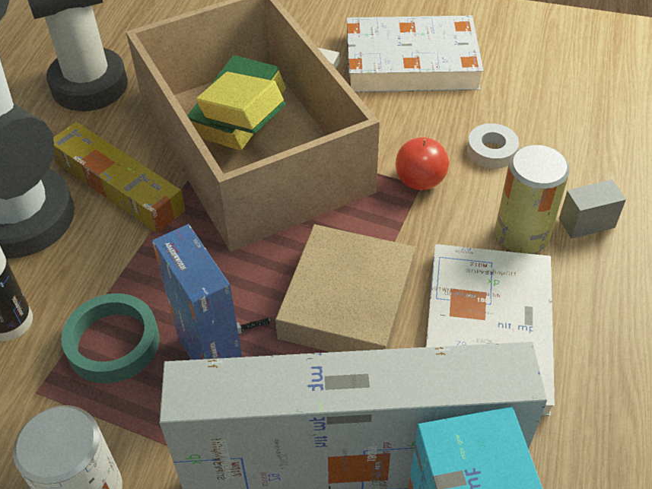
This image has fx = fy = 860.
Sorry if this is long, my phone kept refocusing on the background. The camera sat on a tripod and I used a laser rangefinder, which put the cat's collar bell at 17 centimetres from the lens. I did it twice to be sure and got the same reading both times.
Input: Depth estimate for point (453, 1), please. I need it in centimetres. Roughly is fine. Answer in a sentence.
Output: Along the camera's viewing axis, point (453, 1) is 133 centimetres out.
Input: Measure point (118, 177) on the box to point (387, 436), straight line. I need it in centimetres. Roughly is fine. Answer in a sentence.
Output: The Euclidean distance from point (118, 177) on the box to point (387, 436) measures 52 centimetres.
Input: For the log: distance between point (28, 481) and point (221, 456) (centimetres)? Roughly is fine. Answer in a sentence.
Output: Going straight from point (28, 481) to point (221, 456) covers 17 centimetres.
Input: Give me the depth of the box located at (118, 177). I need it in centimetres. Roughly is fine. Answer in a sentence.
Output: The camera sees the box located at (118, 177) at a depth of 104 centimetres.
